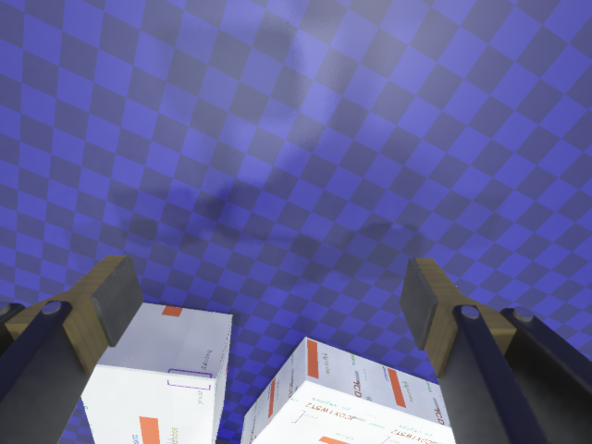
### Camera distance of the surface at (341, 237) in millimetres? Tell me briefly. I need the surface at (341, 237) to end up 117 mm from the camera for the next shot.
154 mm.

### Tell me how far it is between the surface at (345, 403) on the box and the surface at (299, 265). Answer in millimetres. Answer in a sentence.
That's roughly 84 mm.

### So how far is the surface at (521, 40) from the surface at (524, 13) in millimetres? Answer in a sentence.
The distance is about 8 mm.

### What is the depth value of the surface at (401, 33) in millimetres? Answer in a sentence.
The surface at (401, 33) sits about 111 mm away.

